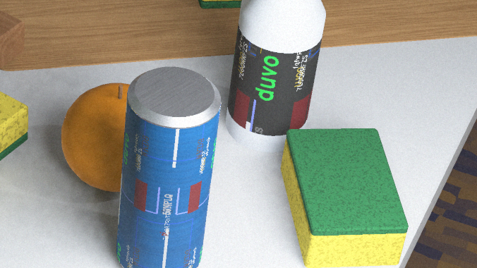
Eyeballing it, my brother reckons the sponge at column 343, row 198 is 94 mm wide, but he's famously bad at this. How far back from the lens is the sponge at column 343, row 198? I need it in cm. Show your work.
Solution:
Actual span ≈ 7.0 cm
Endpoints: (290, 210), (394, 184)
Span in pixels = √((394 - 290)² + (210 - 184)²) = 107 px
Focal length ≈ 1450 px
Depth = focal length × actual span / span in pixels = 1450 × 7.0 / 107 = 94.9 cm
